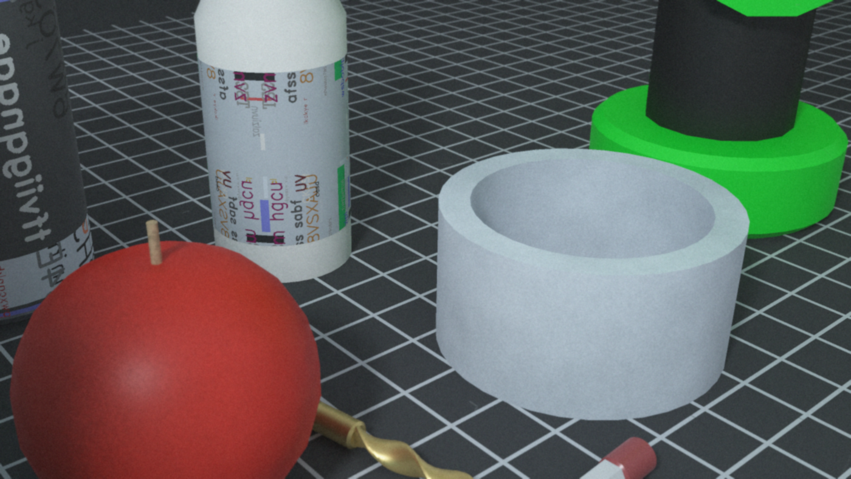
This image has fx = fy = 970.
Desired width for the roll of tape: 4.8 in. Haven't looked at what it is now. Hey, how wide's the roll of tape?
The roll of tape: about 3.5 in.
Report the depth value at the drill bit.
10.3 in.
